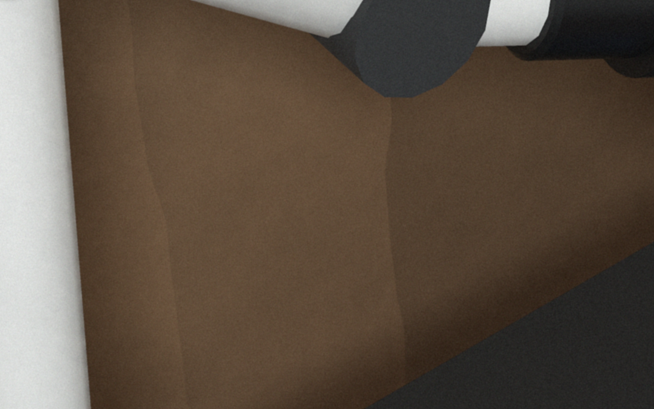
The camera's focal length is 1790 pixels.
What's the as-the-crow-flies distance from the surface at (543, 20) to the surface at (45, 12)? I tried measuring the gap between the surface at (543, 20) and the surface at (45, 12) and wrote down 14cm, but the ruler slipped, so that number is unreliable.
Estimated: 24.9cm.
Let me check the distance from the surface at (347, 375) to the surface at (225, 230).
I'd say 21.8cm.
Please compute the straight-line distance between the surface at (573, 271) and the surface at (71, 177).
Estimated: 89.5cm.
